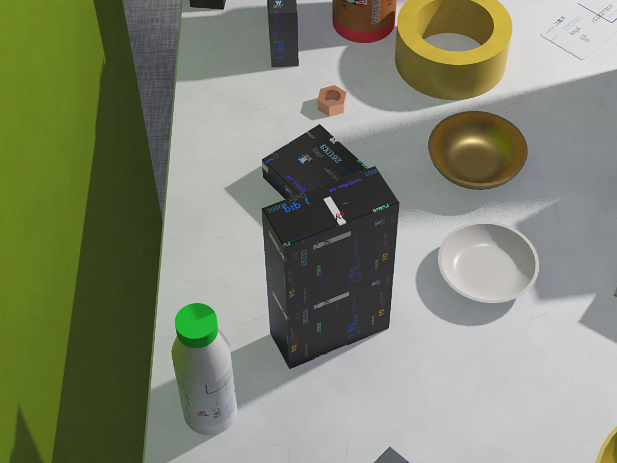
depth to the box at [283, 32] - 113 cm
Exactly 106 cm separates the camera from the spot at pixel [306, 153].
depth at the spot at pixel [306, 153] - 106 cm
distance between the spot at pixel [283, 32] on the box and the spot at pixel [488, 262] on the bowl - 30 cm
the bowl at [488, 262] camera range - 101 cm
